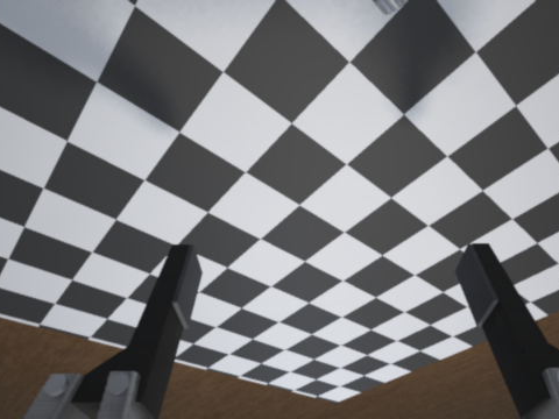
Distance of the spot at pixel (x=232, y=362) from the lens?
about 320 millimeters
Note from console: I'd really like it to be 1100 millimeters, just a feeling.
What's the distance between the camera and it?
about 320 millimeters
